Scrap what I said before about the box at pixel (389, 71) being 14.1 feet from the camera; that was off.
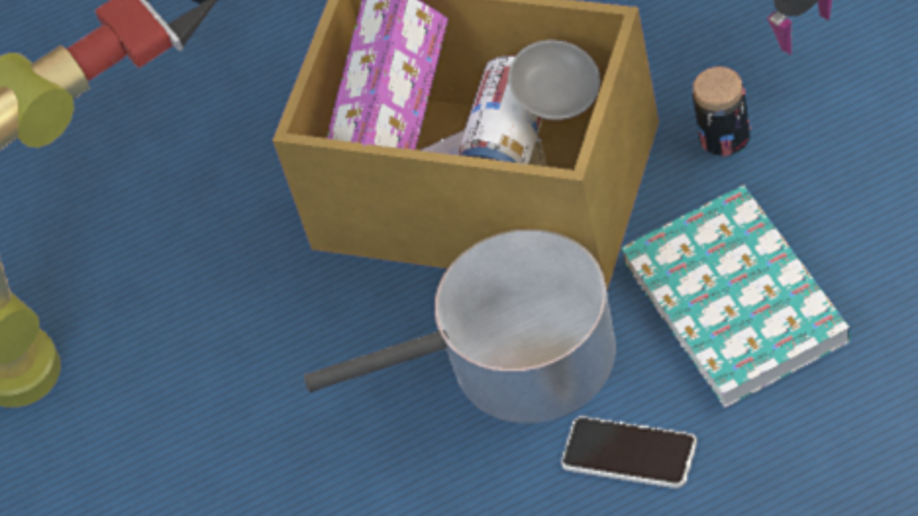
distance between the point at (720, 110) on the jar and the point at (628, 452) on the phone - 1.5 feet.
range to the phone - 11.1 feet.
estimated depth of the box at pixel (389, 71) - 11.4 feet.
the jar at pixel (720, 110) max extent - 0.4 feet.
